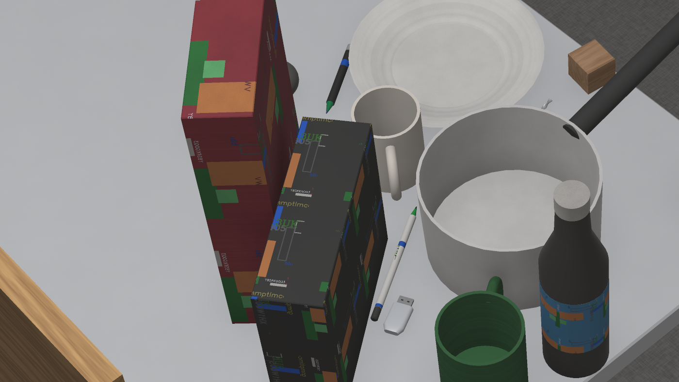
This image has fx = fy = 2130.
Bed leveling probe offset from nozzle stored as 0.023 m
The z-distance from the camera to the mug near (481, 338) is 1.93 m.
